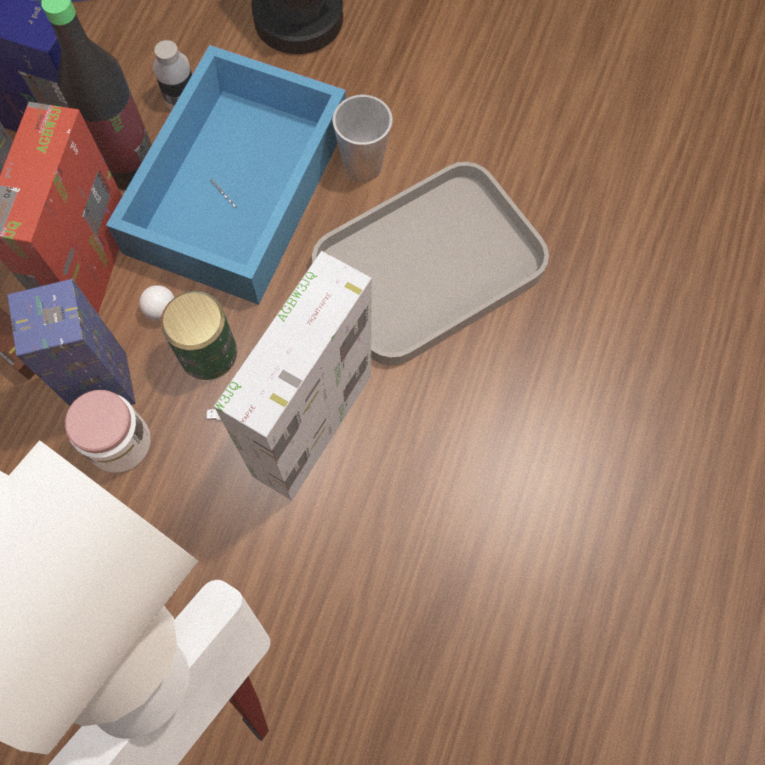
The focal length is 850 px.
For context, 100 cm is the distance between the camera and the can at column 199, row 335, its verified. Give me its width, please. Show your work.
Depth: about 100.0 cm (given)
Edge pixels: (172, 349), (227, 321)
Span in pixels = sqrt((227 - 172)^2 + (349 - 321)^2) = 62 px
Real span = depth * span in pixels / focal length = 100.0 * 62 / 850 = 7.3 cm
